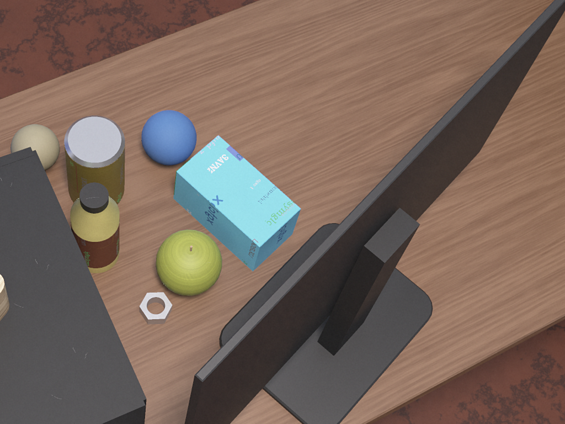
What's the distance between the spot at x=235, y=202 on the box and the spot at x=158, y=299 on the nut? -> about 14.2 cm
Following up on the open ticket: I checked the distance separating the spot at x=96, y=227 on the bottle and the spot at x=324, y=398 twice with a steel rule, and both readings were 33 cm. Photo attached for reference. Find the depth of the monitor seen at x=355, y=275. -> about 112.7 cm
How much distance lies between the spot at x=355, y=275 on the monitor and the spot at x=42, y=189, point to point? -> about 35.1 cm
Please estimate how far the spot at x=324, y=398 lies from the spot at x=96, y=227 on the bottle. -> 33 cm
